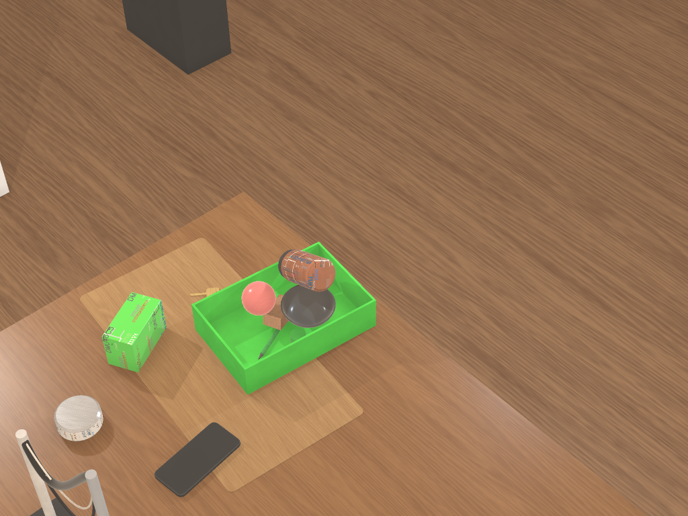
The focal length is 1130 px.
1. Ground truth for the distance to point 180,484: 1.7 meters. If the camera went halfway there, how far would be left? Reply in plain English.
Going by the figure you gave, it's 0.85 meters.
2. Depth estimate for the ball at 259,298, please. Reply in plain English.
1.86 meters from the camera.
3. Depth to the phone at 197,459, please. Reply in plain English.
1.73 meters.
